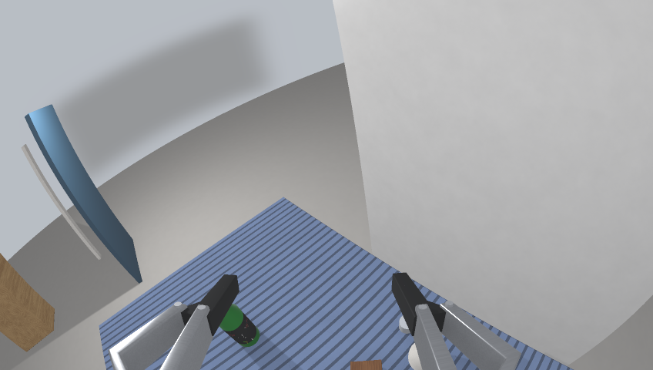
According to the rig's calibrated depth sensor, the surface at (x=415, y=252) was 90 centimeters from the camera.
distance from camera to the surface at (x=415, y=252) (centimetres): 90
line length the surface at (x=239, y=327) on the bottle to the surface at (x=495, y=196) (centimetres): 57.9
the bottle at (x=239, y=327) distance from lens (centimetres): 34.9
